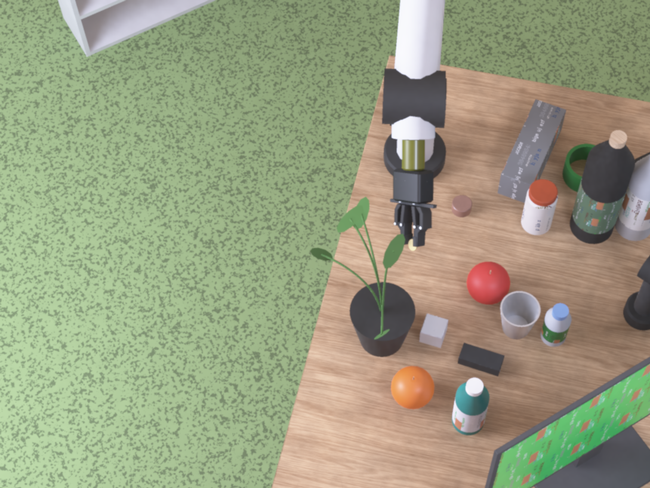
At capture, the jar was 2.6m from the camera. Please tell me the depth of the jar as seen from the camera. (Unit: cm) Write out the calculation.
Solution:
Depth: about 260.0 cm (given)
No estimate is needed, so the answer is 260.0 cm.
